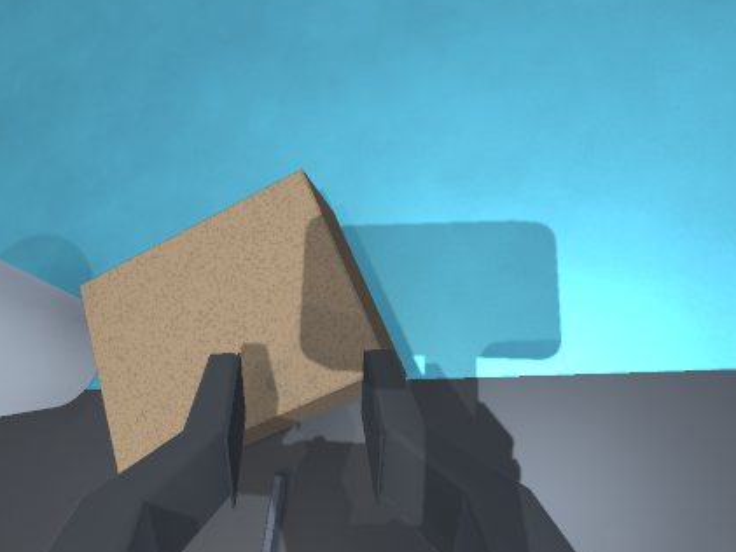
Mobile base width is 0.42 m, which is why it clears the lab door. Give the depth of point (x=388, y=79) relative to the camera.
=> ~0.216 m
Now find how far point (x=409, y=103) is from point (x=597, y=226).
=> ~0.085 m
